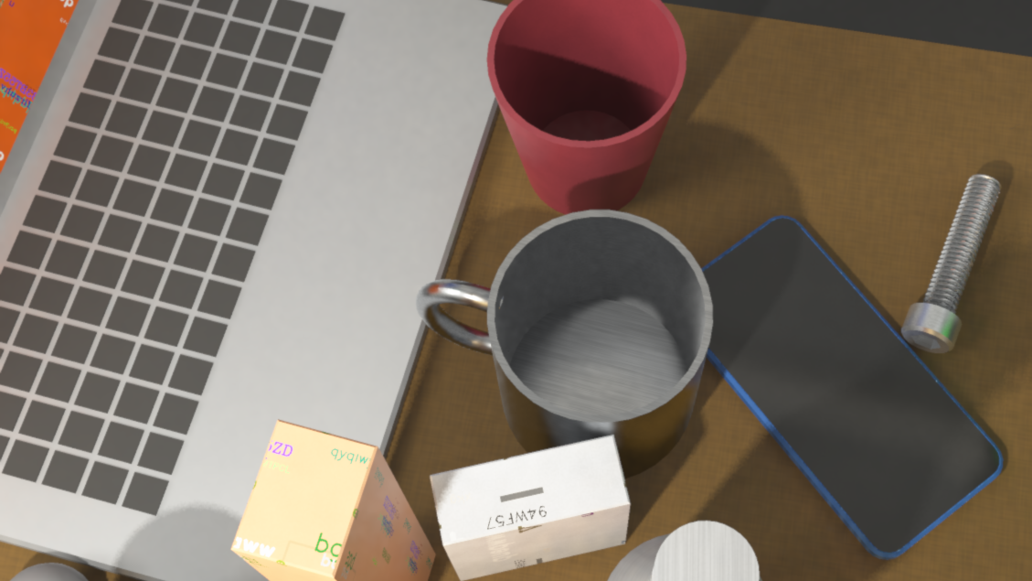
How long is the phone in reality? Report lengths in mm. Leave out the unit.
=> 158
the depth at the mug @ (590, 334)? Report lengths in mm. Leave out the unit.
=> 678
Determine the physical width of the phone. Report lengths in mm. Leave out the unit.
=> 77
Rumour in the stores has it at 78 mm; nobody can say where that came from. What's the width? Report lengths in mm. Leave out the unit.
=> 77
